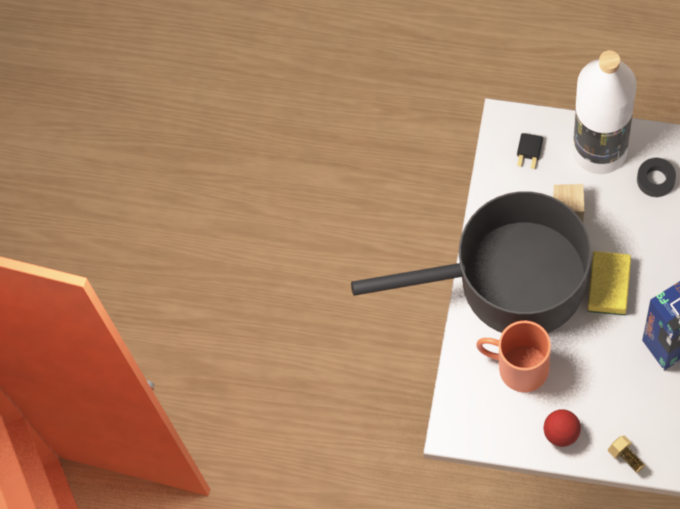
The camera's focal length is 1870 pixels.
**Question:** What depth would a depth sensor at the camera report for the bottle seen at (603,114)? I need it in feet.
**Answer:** 9.2 ft.

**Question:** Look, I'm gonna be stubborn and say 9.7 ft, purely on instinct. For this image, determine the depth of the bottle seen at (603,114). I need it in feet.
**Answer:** 9.2 ft.

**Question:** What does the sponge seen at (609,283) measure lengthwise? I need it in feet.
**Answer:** 0.3 ft.

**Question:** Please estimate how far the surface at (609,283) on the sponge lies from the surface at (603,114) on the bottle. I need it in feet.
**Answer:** 0.9 ft.

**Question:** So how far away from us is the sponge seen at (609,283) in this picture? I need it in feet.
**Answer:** 9.5 ft.

